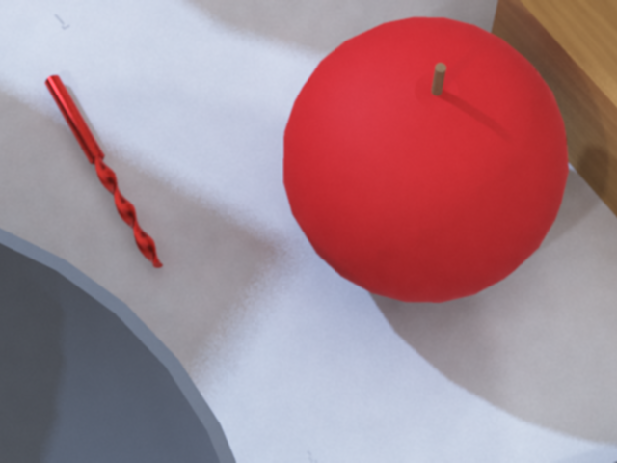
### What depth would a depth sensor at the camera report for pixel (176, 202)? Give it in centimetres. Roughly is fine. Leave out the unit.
42

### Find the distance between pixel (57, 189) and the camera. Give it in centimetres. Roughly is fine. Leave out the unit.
42

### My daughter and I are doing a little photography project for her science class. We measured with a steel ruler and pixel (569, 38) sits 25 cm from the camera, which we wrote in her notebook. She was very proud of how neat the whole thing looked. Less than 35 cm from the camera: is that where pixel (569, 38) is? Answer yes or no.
Yes.

